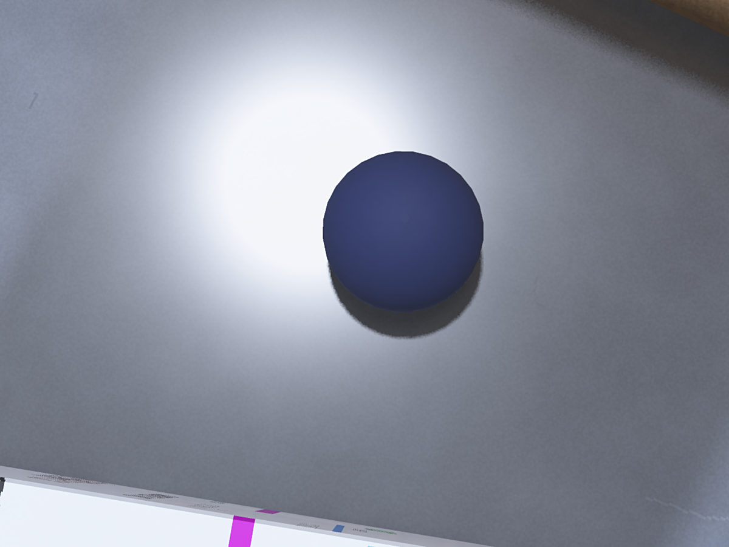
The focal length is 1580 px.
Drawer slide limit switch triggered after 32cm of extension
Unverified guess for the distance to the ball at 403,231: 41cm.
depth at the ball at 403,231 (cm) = 37
